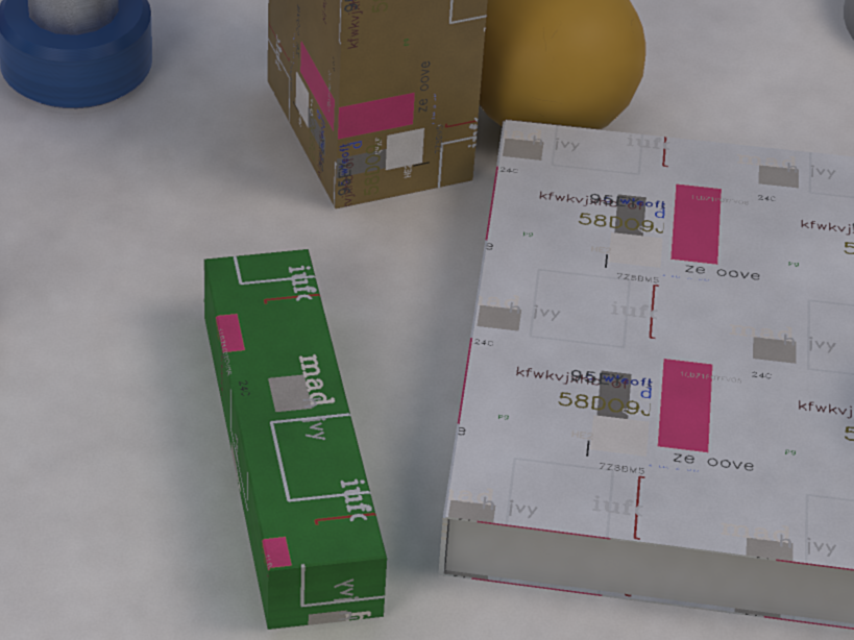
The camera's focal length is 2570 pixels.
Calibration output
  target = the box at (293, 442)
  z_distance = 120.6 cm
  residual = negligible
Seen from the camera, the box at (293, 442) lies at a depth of 120.6 cm.
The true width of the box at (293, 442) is 5.8 cm.
